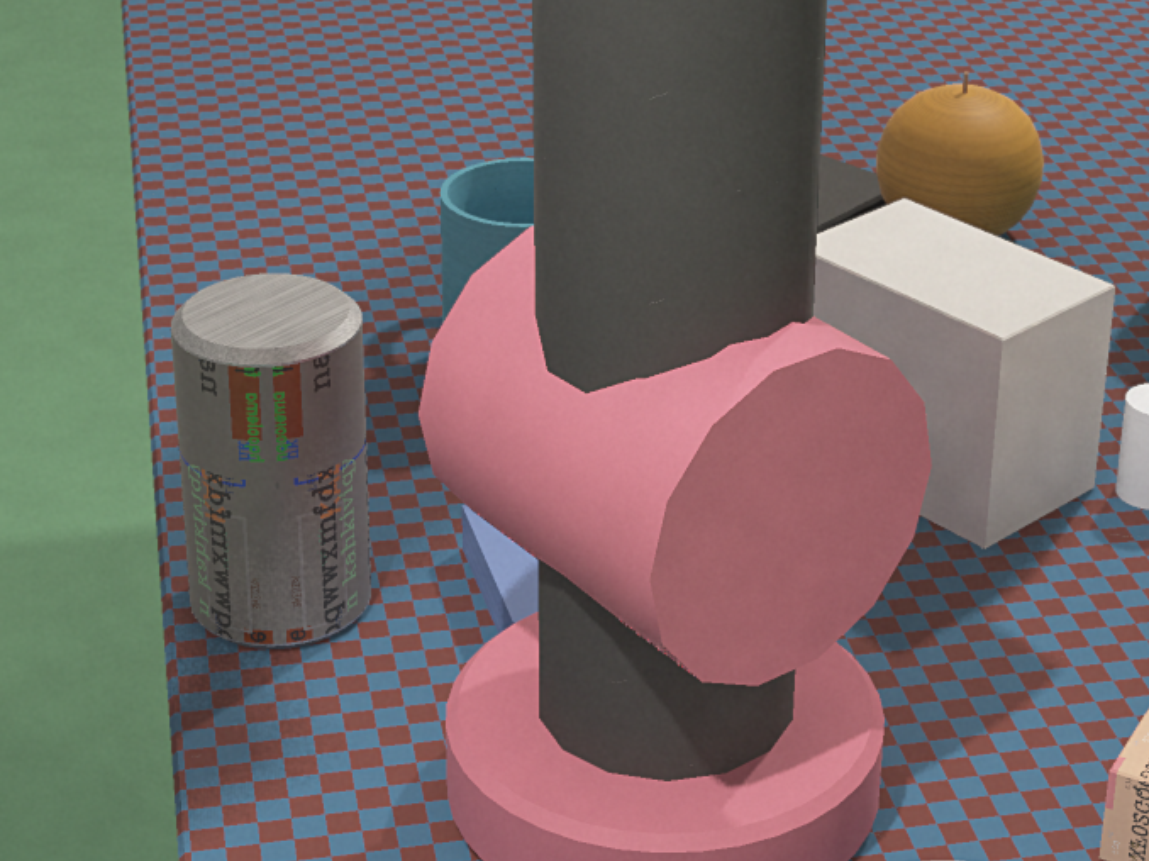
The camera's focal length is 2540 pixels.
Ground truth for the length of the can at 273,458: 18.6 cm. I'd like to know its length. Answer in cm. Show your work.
Actual size = 18.6 cm (from the question)
There's nothing to calculate: the length is 18.6 cm.
